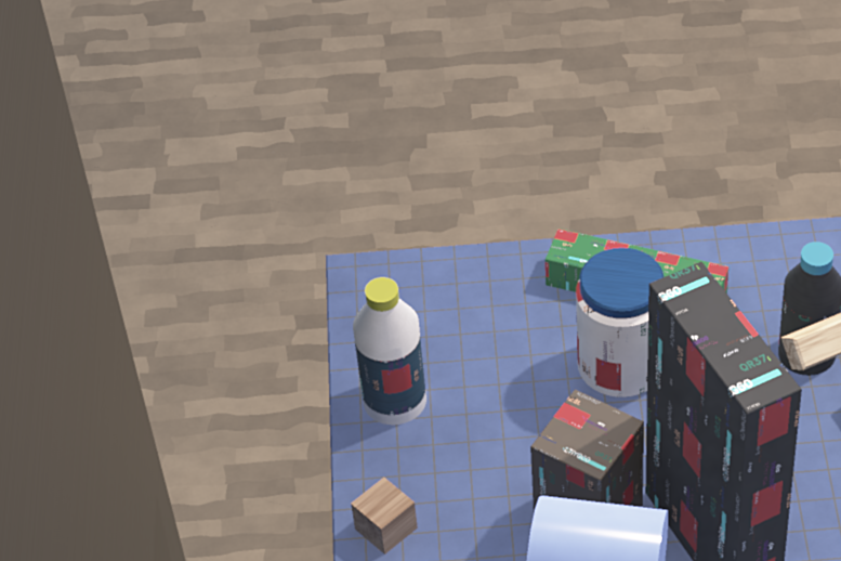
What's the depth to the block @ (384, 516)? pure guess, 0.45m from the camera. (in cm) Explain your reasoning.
Real size: about 5.5 cm
Edges: (361, 534), (407, 496)
Apparent size = sqrt((407 - 361)^2 + (534 - 496)^2) = 60 px
Focal length: about 2250 px
Depth = focal length * real size / apparent size = 2250 * 5.5 / 60 = 206.2 cm
